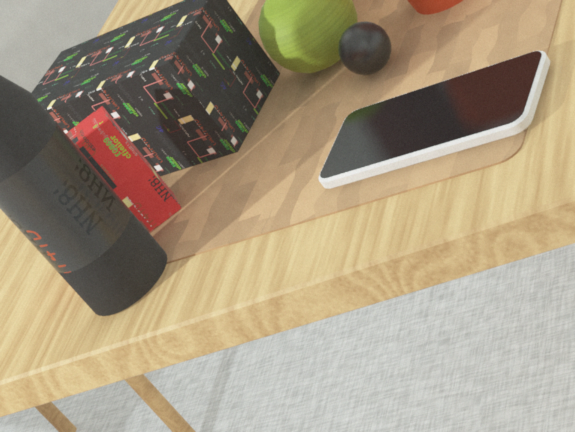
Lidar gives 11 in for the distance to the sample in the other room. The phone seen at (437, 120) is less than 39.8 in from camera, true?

yep

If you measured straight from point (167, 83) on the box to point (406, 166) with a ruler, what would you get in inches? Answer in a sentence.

That's roughly 8 in.

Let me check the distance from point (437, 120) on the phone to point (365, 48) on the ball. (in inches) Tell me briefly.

Around 4.3 in, point to point.

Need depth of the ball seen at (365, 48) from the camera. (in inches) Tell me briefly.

Approximately 34.6 in.

